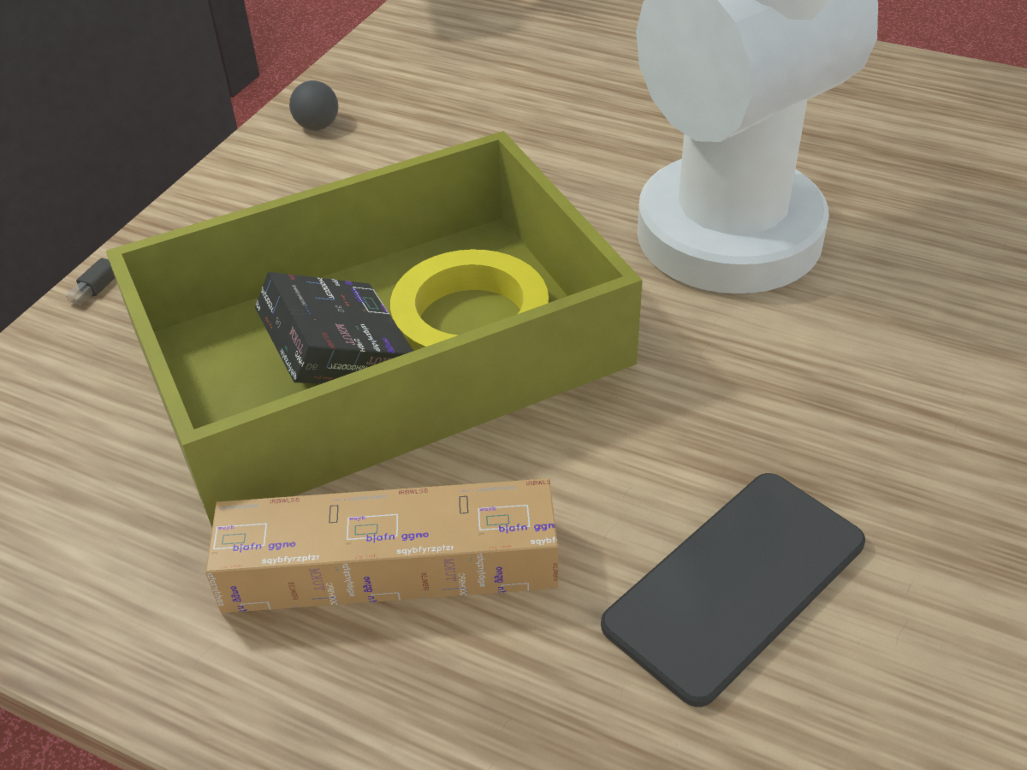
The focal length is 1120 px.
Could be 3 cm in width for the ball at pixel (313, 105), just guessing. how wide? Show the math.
Depth ≈ 97.0 cm
Endpoints: (296, 87), (331, 122)
Size in pixels = √((331 - 296)² + (122 - 87)²) = 49 px
Physical size = depth · size in pixels / focal length = 97.0 · 49 / 1120 = 4.2 cm
